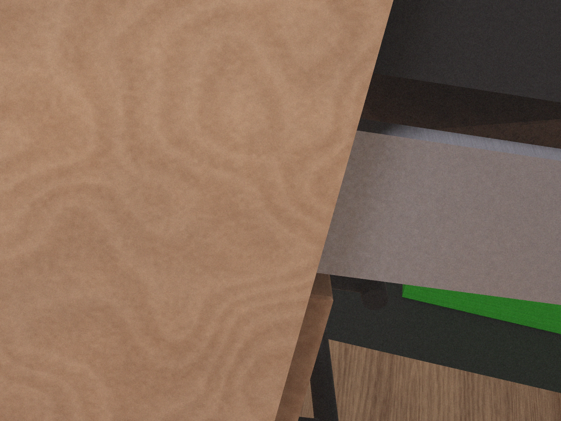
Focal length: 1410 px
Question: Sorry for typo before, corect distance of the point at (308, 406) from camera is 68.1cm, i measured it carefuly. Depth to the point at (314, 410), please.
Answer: 52.1cm

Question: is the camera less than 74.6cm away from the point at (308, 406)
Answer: Yes

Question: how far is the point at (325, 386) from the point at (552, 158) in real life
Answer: 16.6cm

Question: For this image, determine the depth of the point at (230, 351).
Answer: 41.5cm

